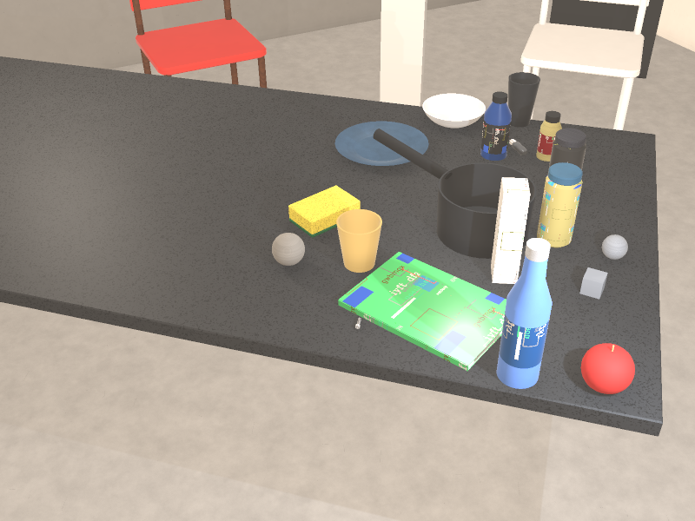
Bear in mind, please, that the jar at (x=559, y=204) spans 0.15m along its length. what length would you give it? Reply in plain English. It's 0.15m long.
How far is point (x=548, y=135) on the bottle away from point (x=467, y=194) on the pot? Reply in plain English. I get 0.26m.
